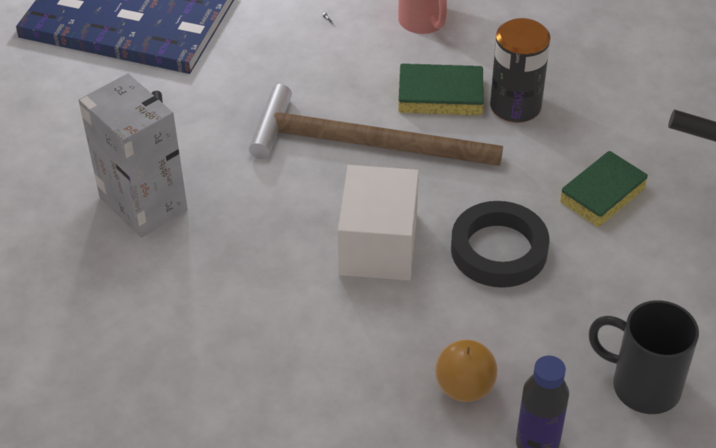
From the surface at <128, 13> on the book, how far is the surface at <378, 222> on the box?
0.55 metres.
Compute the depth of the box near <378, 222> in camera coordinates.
1.49 metres.
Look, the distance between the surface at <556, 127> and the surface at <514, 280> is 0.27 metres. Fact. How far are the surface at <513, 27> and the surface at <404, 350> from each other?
0.44 metres.
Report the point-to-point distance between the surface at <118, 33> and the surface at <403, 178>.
0.5 metres.
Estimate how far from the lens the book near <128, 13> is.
1.83 metres.
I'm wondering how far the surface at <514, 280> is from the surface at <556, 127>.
0.27 metres.
